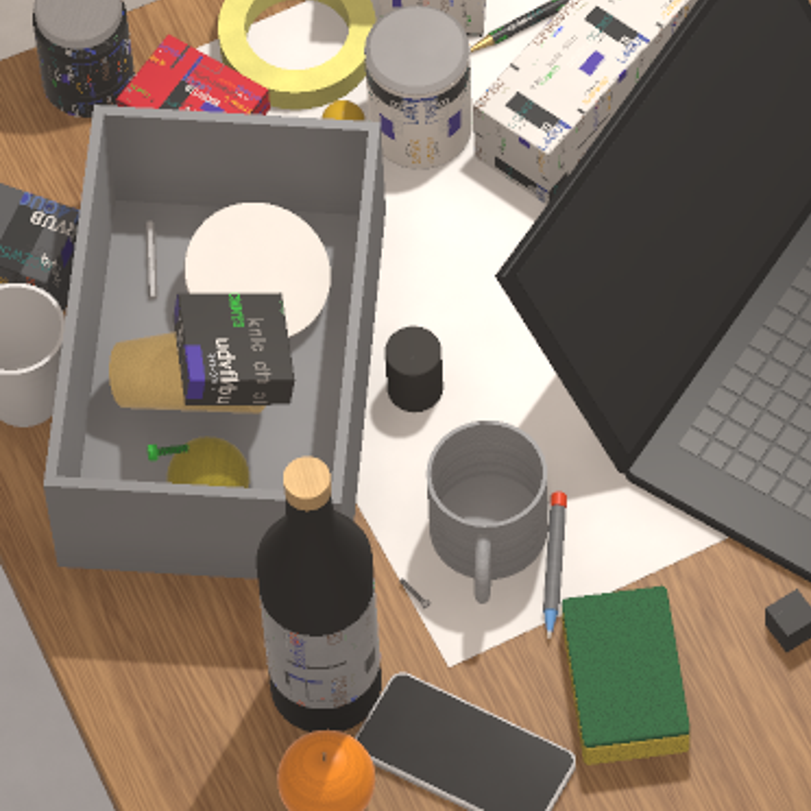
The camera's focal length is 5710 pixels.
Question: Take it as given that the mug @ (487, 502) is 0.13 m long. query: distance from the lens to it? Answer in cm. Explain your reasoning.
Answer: True span = 13.0 cm (as stated)
Edge pixels: (487, 421), (487, 600)
Apparent span = 600 - 421 = 179 px
Depth = focal length × true span / apparent span = 5710 × 13.0 / 179 = 414.7 cm
